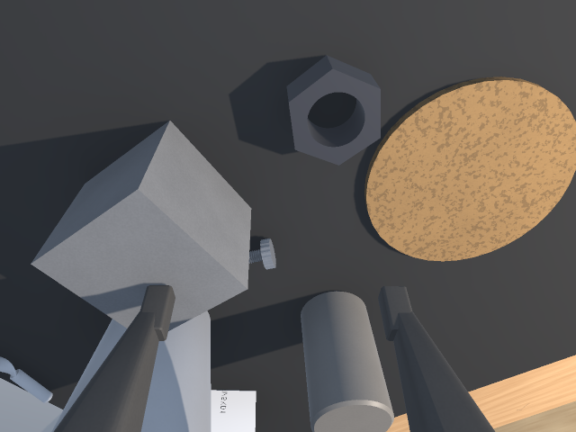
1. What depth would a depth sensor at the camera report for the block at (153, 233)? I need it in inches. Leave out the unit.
5.1
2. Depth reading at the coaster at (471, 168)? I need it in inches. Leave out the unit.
6.9
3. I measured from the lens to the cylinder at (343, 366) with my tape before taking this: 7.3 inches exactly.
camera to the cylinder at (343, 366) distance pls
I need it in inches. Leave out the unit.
7.3
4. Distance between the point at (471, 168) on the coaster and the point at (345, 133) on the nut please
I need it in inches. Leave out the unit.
2.4
